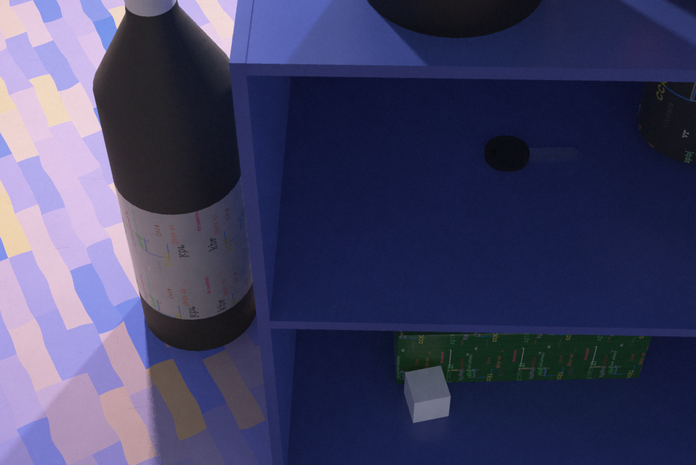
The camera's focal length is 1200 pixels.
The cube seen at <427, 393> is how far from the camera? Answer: 32.9 inches
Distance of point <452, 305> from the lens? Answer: 26.7 inches
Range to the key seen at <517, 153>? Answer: 29.5 inches
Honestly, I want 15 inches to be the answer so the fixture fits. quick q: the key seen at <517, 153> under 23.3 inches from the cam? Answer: No
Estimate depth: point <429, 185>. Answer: 29 inches
